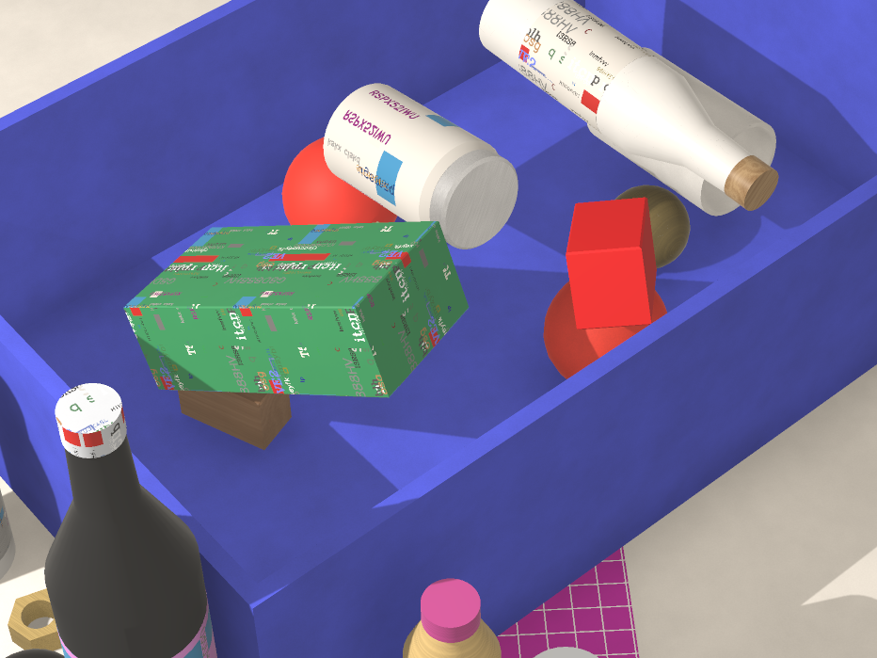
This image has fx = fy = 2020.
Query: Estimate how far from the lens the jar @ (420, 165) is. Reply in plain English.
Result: Along the camera's viewing axis, the jar @ (420, 165) is 123.8cm out.
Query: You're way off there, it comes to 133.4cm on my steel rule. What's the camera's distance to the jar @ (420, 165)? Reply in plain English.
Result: Measured from the camera, the jar @ (420, 165) is 133.4cm away.
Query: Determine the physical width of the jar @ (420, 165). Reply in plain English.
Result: Edge to edge, the jar @ (420, 165) spans 7.2cm.
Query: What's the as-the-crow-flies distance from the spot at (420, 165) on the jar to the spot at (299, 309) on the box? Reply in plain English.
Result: In the real scene, the spot at (420, 165) on the jar and the spot at (299, 309) on the box are separated by 15.8cm, point to point.
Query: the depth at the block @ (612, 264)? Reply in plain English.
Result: Seen from the camera, the block @ (612, 264) lies at a depth of 126.7cm.
